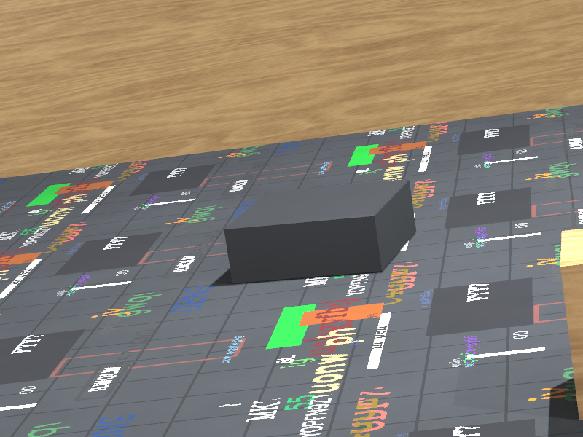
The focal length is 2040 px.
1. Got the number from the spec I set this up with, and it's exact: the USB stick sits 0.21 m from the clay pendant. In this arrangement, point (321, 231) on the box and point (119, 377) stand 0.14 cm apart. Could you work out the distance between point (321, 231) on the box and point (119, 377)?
It looks closer to 0.142 m, so I'd double-check that 0.14 cm.
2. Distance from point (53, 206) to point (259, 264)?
~0.289 m
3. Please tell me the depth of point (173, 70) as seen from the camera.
~3.134 m
